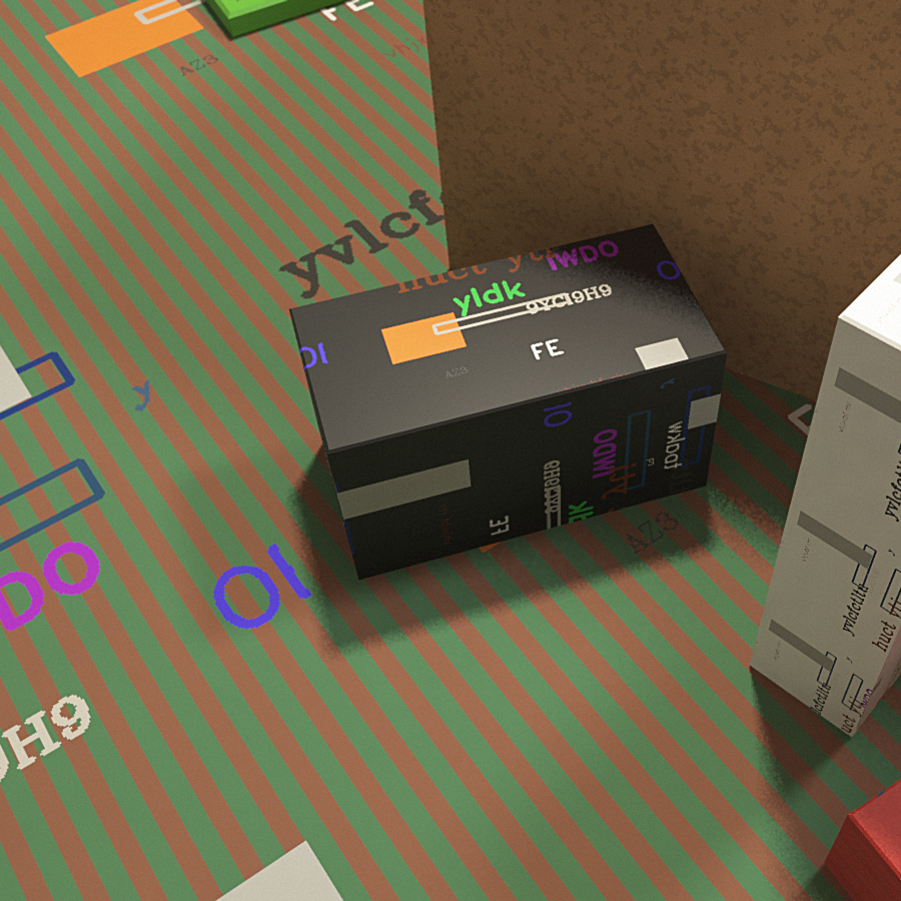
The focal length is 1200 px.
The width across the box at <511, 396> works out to 13 cm.
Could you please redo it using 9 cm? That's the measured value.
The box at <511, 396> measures 9 cm across.
